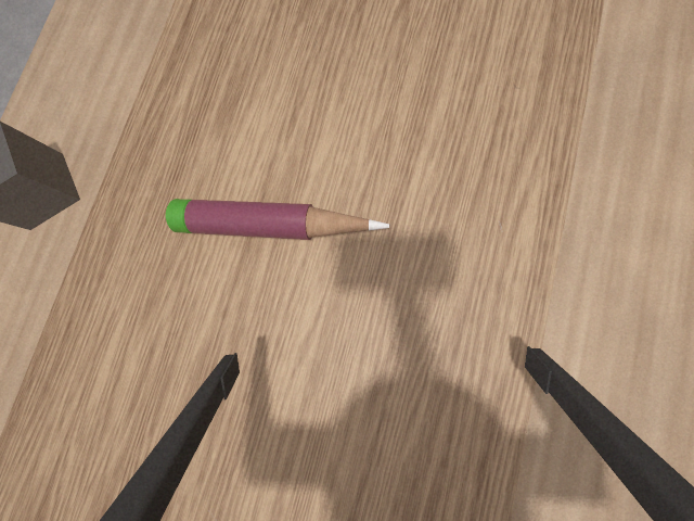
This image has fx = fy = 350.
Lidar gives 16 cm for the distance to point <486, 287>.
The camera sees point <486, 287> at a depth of 16 cm.
